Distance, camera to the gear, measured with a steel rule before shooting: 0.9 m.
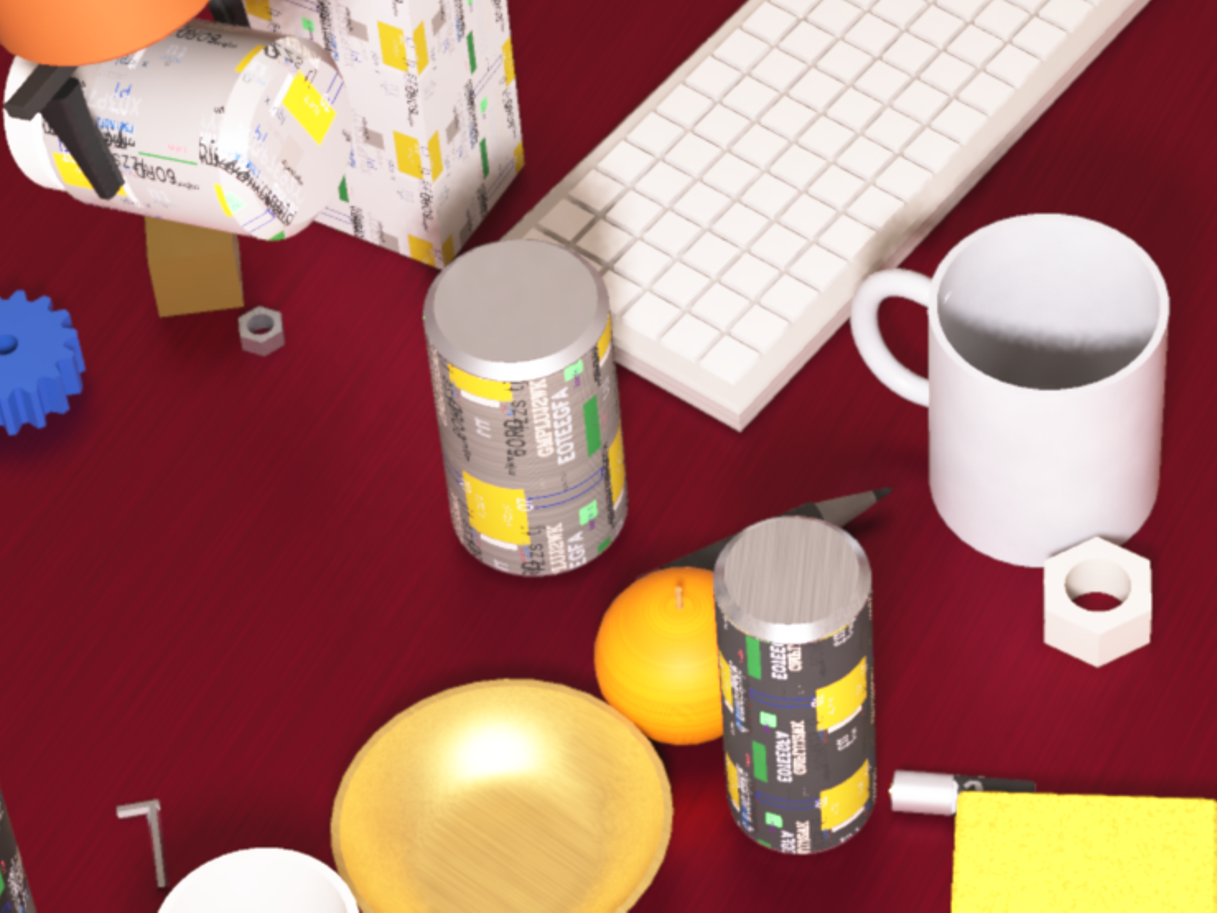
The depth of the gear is 0.9 m.
